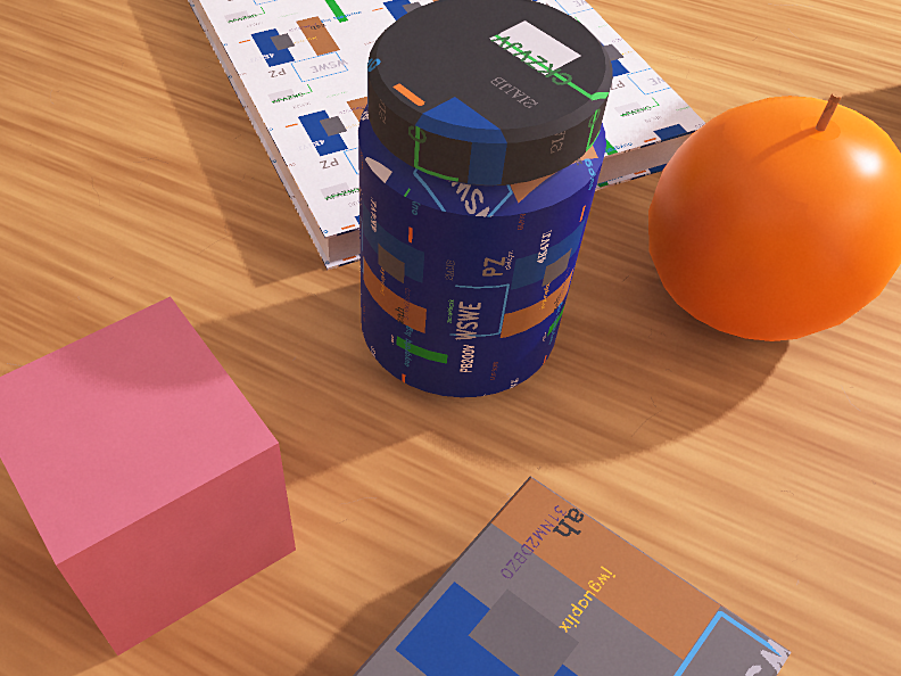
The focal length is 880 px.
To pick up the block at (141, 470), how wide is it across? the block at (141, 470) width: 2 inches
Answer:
2 inches
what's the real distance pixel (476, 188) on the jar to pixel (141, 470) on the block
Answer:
3.7 inches
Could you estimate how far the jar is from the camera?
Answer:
7.6 inches
